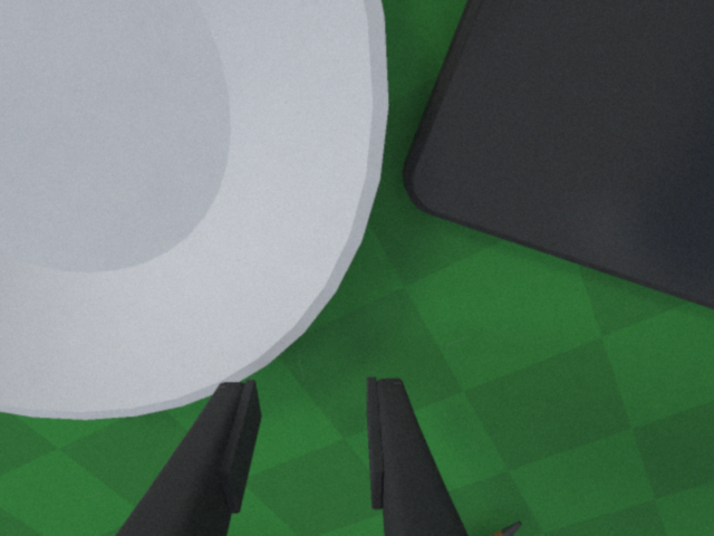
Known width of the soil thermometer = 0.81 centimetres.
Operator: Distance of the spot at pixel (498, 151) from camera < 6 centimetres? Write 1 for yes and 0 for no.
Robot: 0
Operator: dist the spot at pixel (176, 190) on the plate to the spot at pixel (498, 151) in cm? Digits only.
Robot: 8
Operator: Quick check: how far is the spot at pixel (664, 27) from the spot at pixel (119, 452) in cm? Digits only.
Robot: 21
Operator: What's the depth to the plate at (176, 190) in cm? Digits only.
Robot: 10
